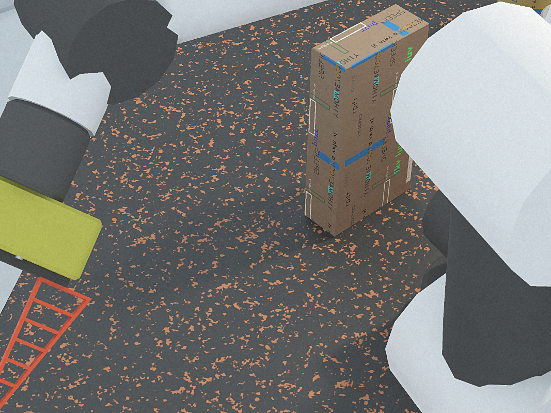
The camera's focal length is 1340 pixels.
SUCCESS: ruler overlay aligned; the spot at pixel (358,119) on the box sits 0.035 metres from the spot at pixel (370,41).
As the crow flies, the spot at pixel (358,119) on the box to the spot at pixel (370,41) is 0.035 metres.
